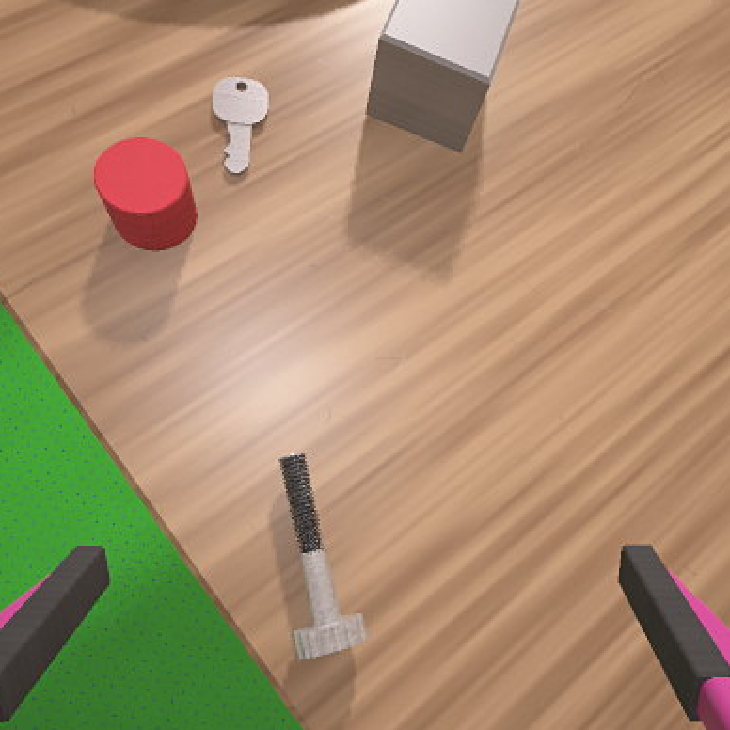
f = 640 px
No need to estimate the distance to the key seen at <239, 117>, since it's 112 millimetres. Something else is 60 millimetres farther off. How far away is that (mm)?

172

